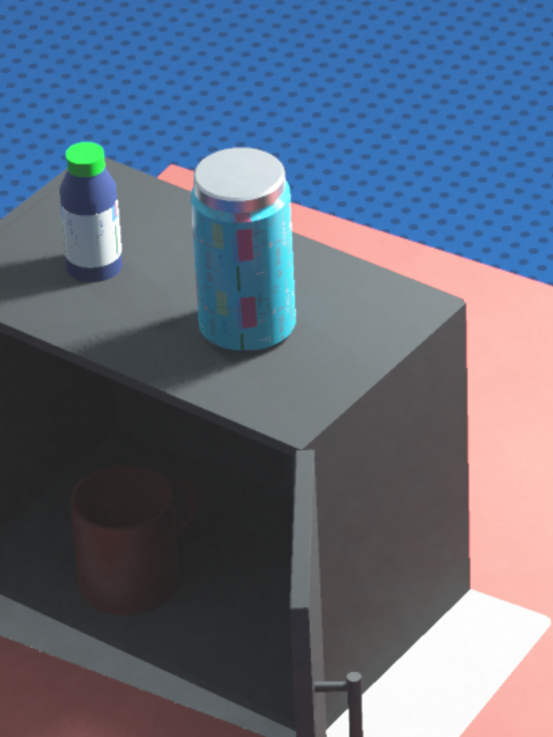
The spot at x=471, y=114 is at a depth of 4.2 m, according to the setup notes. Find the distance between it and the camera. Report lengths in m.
4.2
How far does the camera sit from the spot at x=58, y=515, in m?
2.87
